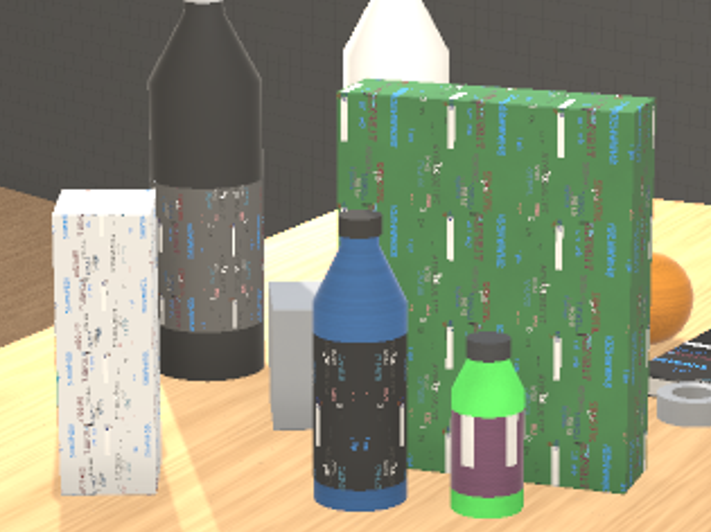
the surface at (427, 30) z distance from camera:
2.12 metres
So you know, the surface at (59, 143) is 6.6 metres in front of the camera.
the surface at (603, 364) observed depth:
1.75 metres
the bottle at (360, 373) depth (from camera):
1.71 metres
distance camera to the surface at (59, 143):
6.6 metres
